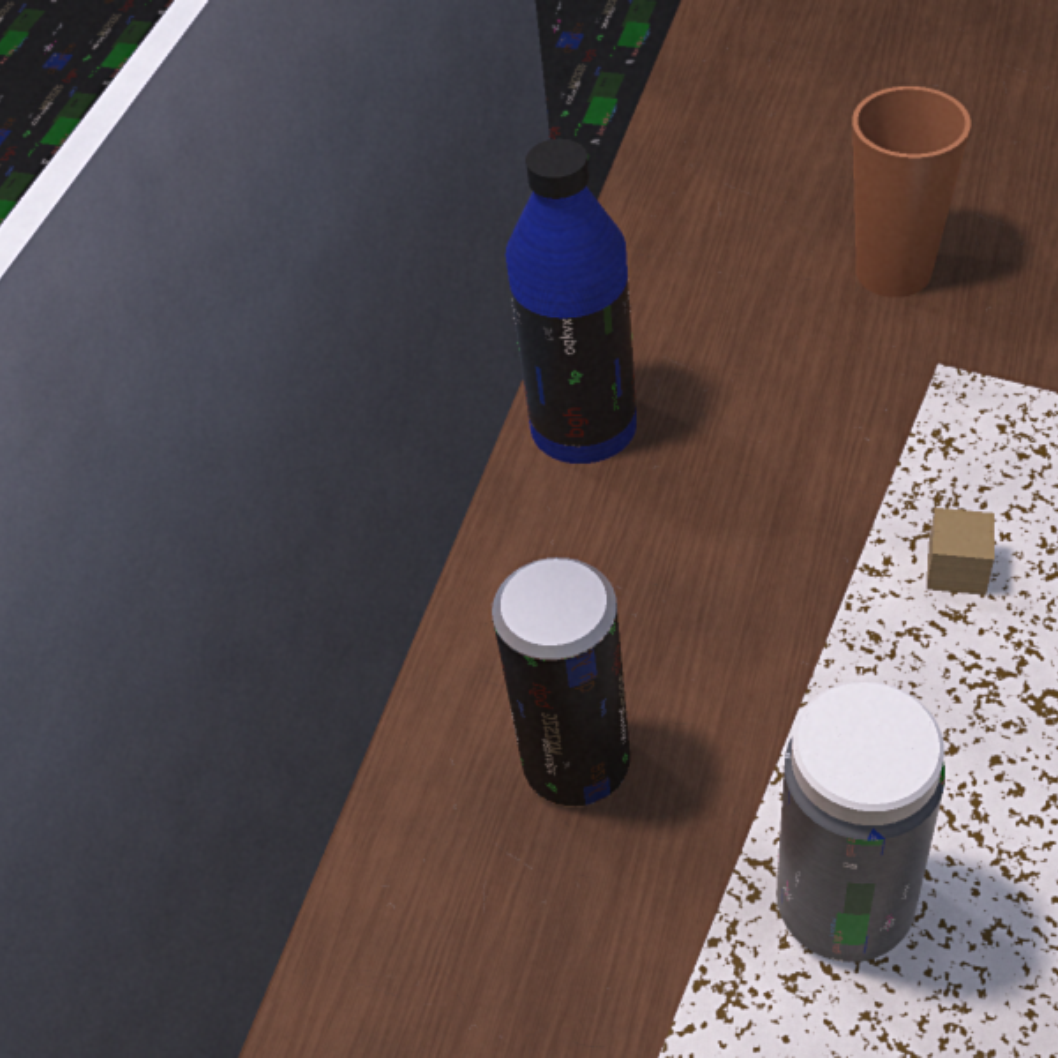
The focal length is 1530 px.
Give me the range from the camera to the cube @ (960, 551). 77.4 cm
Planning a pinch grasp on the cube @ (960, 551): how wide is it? 3.2 cm
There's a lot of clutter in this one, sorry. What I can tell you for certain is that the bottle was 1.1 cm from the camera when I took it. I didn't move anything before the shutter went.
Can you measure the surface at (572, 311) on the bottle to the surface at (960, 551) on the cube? 23.2 cm
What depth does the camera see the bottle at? About 78 cm, going by the photo. Is 1.1 cm a typo?
